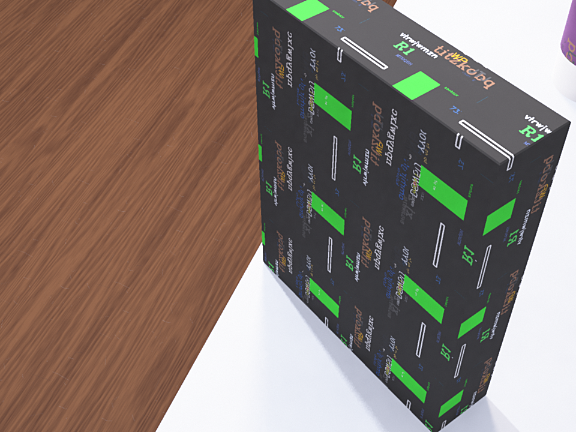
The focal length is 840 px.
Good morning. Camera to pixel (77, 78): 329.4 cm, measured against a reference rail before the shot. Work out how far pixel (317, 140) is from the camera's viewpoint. 76 cm from the camera.
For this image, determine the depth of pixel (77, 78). 329.4 cm from the camera.
